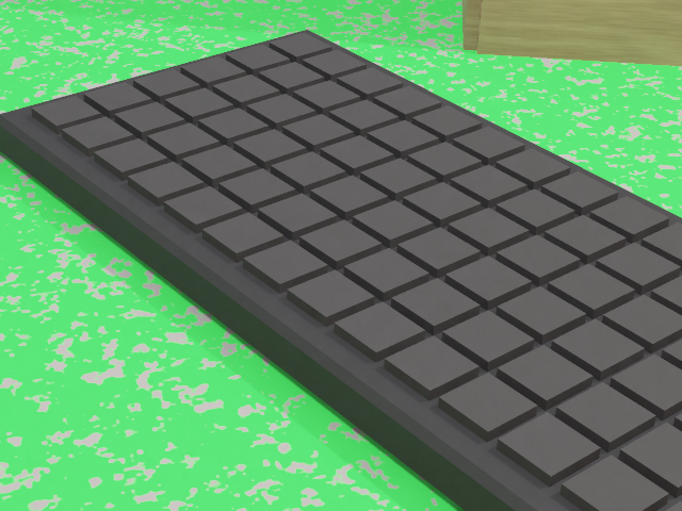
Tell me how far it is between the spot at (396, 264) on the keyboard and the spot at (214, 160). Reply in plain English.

Just about 77 mm.

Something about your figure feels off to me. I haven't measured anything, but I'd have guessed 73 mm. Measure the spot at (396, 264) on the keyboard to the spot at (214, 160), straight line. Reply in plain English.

77 mm or so.

